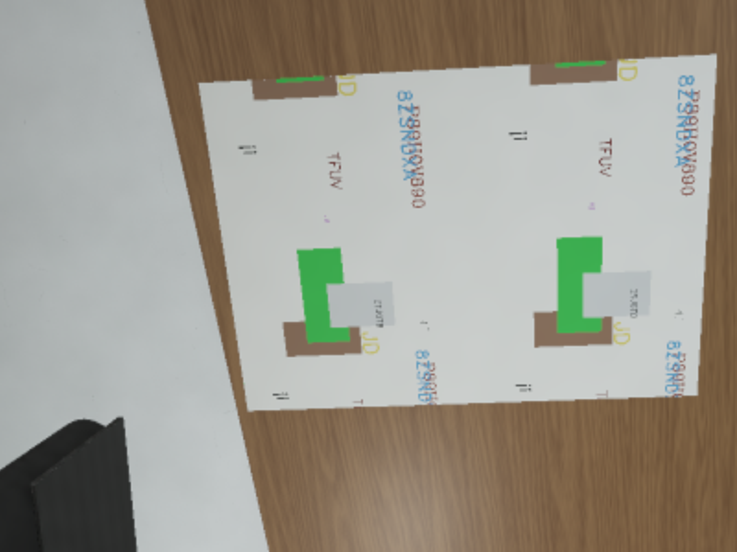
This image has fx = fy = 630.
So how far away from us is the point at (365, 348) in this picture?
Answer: Approximately 41.2 cm.
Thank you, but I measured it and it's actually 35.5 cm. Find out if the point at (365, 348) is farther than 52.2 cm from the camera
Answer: No.
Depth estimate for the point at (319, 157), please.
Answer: Approximately 33.2 cm.
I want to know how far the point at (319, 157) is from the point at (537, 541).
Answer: Approximately 25.9 cm.
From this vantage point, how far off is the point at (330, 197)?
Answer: Approximately 33.6 cm.
